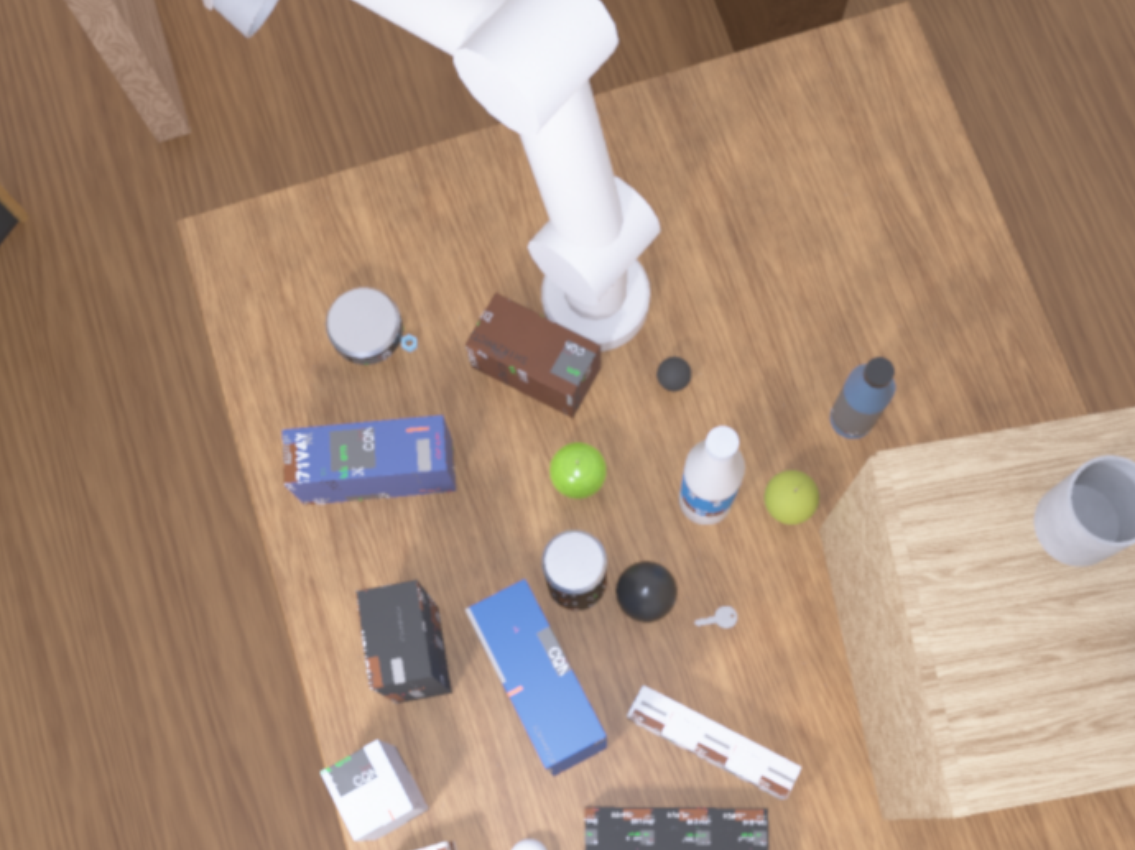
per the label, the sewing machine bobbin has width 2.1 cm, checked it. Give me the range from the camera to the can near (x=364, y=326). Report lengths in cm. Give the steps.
Real size ≈ 8.3 cm
Edge pixels: (331, 342), (397, 309)
Size in pixels = √((397 - 331)² + (342 - 309)²) = 74 px
Focal length ≈ 1370 px
Distance from the camera = focal length · real size / size in pixels = 1370 · 8.3 / 74 = 153.7 cm
